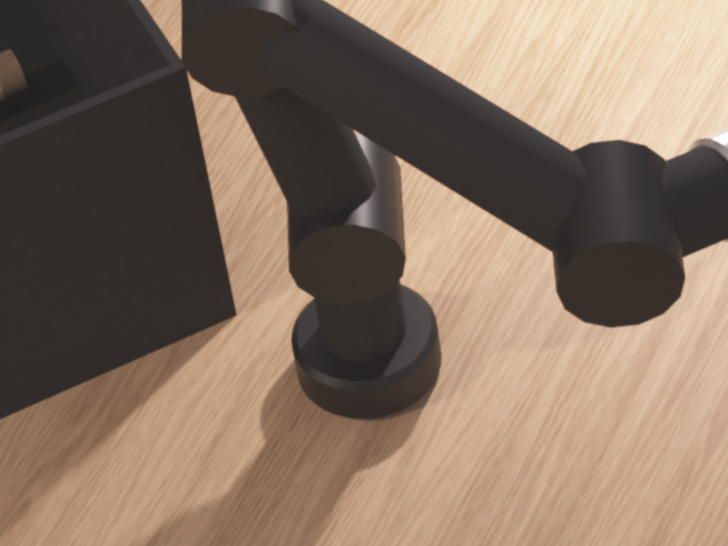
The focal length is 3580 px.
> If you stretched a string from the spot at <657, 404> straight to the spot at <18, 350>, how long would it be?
39cm.
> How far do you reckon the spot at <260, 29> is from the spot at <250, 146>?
41cm.
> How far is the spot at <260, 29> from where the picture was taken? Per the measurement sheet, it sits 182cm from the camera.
182cm.
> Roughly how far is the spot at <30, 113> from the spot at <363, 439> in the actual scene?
35cm.
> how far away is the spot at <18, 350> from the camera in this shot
204cm.
